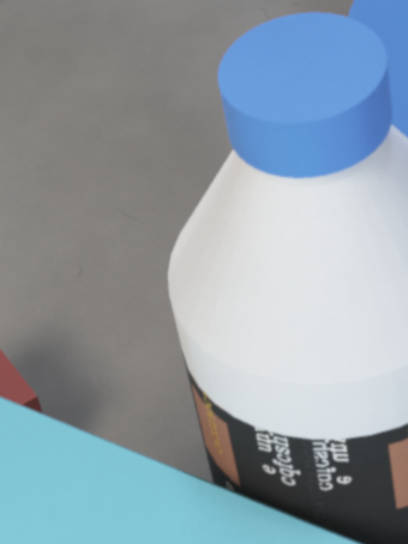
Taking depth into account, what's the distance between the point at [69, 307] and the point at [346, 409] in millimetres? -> 190
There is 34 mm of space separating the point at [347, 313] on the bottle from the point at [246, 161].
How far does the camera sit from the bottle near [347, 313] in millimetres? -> 370
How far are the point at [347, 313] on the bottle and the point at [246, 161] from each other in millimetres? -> 34
